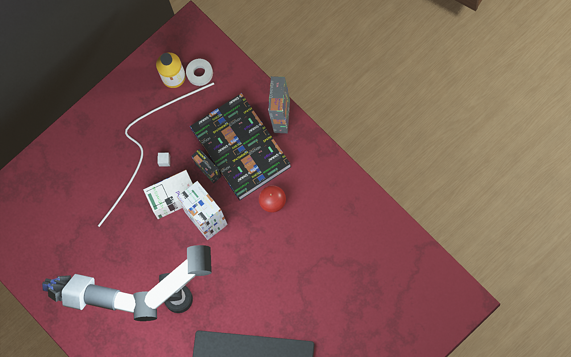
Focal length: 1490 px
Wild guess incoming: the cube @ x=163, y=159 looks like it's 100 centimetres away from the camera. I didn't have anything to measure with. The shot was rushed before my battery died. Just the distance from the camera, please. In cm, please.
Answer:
391
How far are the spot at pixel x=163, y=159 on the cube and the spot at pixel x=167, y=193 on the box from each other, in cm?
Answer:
12
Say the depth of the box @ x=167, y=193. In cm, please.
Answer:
383
